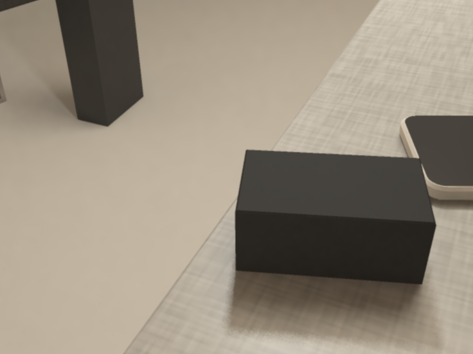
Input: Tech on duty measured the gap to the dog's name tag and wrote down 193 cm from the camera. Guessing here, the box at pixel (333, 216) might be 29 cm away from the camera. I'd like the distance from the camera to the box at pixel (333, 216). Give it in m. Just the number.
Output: 0.23
